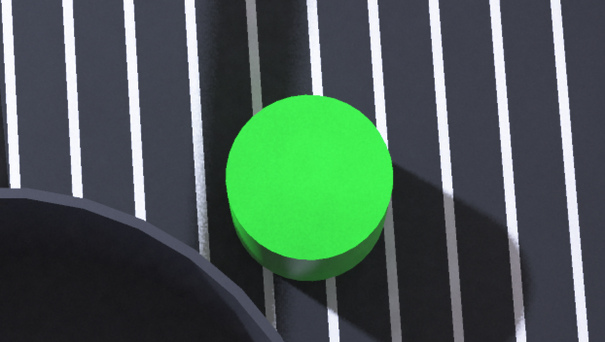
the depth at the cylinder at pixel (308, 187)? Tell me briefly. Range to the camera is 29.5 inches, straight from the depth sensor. From what you told me, 29.5 inches.
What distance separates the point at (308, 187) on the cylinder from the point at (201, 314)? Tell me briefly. Straight line: 2.8 inches.
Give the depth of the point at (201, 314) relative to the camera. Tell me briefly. 31.3 inches from the camera.
